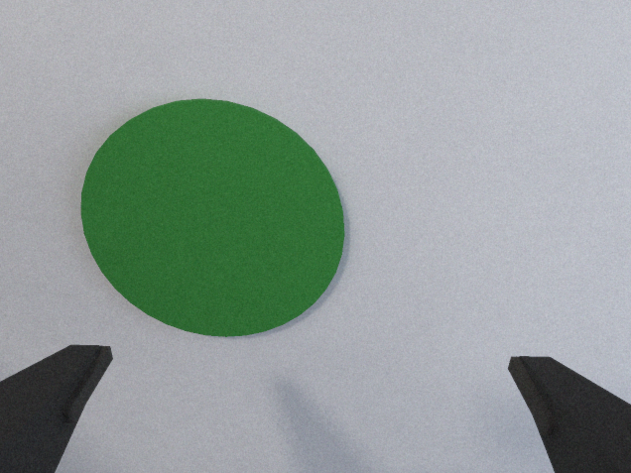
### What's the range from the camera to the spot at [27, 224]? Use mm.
174 mm

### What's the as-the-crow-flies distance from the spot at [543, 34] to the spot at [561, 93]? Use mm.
21 mm

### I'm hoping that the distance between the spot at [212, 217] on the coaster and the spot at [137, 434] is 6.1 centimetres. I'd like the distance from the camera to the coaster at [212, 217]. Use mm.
167 mm

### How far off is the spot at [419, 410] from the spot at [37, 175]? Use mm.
191 mm

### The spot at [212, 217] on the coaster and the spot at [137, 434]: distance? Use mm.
132 mm

